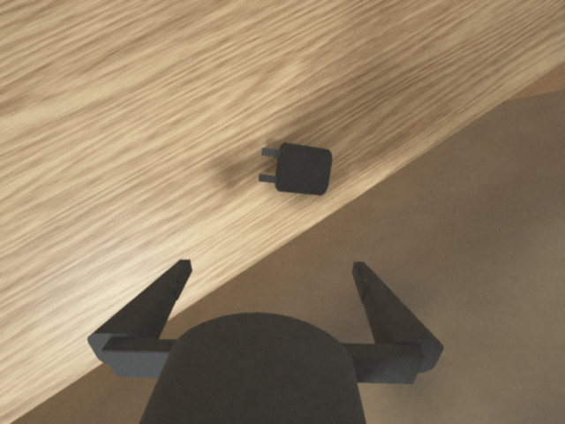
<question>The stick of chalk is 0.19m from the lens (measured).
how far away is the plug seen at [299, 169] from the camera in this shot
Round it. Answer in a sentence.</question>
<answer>Along the camera's viewing axis, the plug seen at [299, 169] is 0.21m out.</answer>
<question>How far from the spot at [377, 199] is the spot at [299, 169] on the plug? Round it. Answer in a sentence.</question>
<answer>A straight line from the spot at [299, 169] on the plug to the spot at [377, 199] would be 0.3m long.</answer>
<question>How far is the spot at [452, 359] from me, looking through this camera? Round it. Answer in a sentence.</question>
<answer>Along the camera's viewing axis, the spot at [452, 359] is 0.19m out.</answer>
